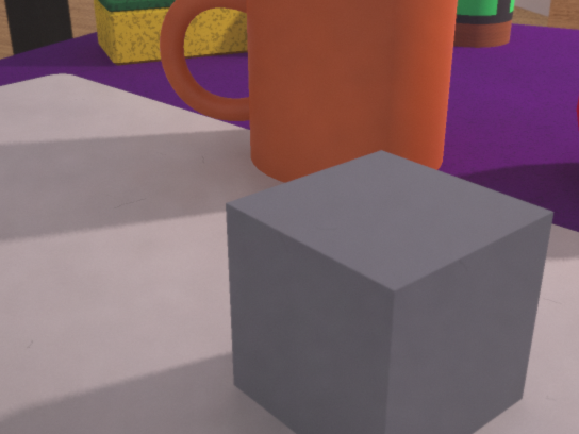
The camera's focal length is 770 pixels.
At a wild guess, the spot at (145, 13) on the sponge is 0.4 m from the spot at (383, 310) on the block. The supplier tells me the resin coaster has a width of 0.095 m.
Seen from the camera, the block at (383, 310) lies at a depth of 0.137 m.
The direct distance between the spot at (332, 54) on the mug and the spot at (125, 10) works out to 0.228 m.
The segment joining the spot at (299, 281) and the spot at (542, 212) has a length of 0.054 m.
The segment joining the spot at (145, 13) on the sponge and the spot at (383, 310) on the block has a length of 0.371 m.
